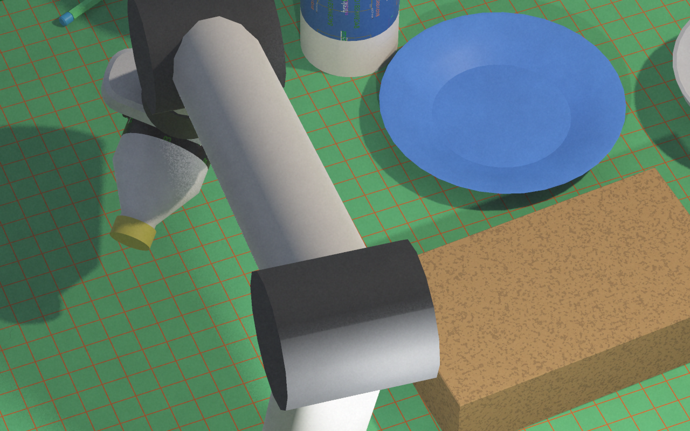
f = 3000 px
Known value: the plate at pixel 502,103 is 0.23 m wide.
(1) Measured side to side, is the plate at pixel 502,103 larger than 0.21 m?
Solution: yes
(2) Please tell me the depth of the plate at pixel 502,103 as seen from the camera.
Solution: 2.83 m
